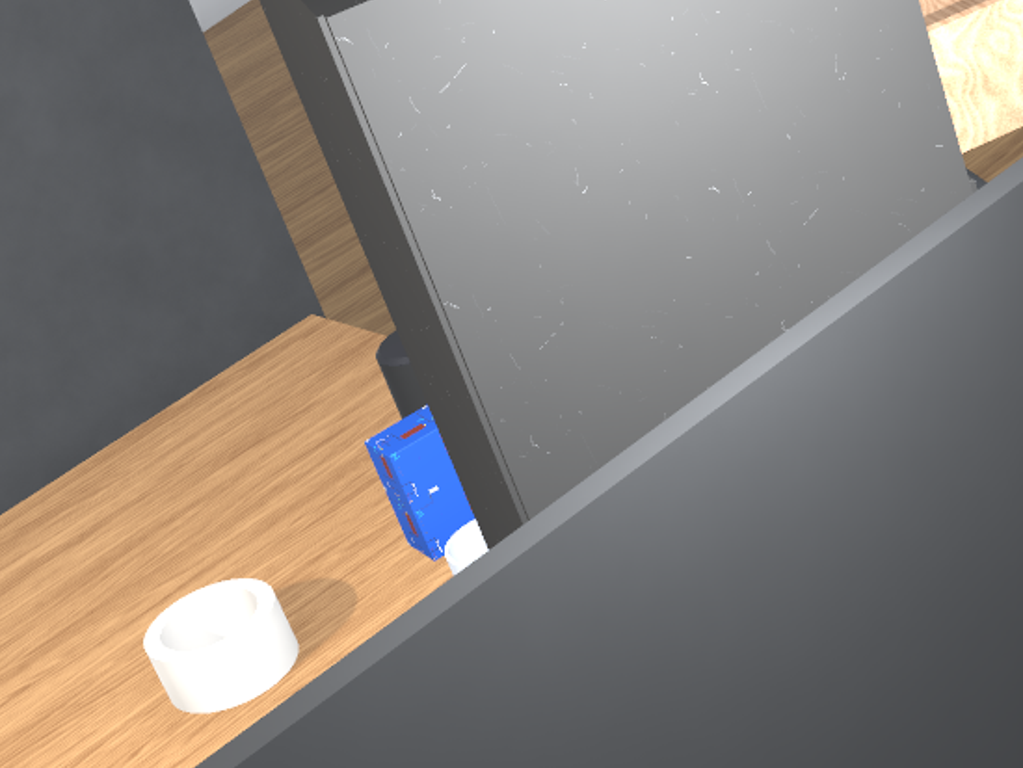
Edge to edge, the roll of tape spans 0.1 m.
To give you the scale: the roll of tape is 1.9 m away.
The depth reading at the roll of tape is 1.9 m.
